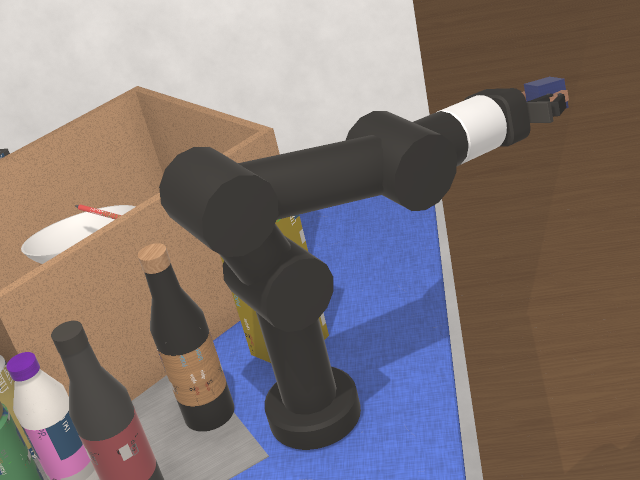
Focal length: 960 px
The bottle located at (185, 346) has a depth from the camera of 101.6 centimetres.
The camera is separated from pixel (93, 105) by 149.6 centimetres.
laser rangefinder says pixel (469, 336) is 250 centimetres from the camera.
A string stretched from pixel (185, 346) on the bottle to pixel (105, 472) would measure 15.8 centimetres.
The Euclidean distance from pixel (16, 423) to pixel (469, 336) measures 157.7 centimetres.
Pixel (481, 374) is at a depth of 237.5 centimetres.
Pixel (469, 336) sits 250 centimetres from the camera.
